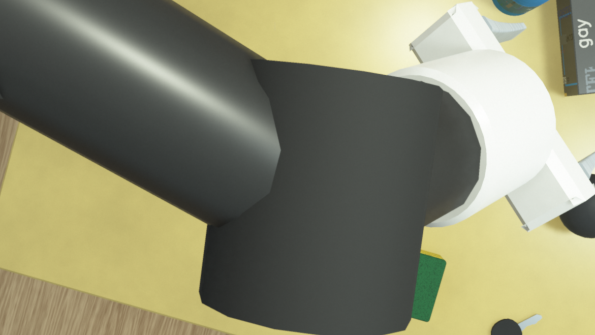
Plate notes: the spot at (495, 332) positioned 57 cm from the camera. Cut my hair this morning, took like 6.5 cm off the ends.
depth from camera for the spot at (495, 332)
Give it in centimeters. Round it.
57 cm
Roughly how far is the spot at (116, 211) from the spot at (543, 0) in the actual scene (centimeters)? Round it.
33 cm
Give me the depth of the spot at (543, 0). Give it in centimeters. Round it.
51 cm
